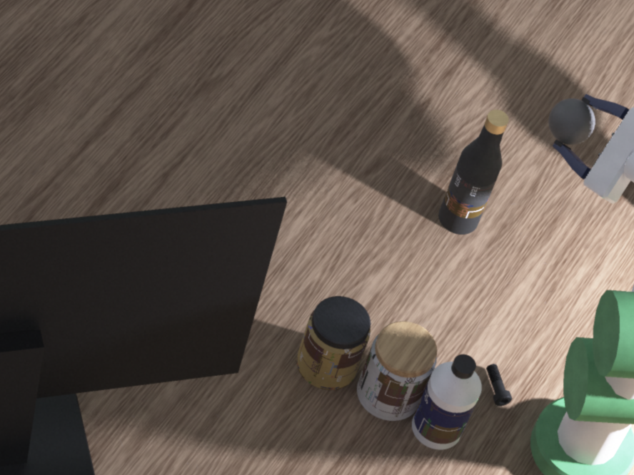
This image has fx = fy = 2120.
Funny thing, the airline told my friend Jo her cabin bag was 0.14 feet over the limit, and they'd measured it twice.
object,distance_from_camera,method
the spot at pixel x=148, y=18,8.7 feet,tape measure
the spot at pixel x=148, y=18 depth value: 8.7 feet.
